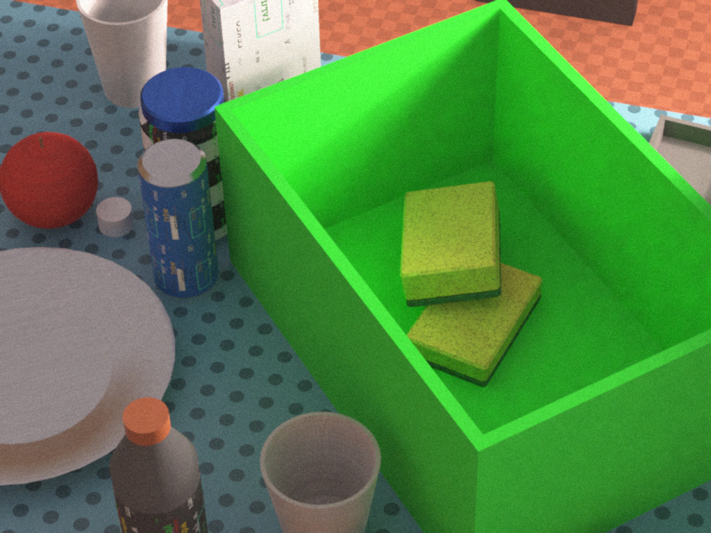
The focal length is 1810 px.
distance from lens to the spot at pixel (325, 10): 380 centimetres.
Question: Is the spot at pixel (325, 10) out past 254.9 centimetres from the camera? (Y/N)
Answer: Y

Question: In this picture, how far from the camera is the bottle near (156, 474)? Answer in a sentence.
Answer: The depth of the bottle near (156, 474) is 148.5 centimetres.

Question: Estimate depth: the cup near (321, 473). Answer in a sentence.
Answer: The camera sees the cup near (321, 473) at a depth of 164.6 centimetres.

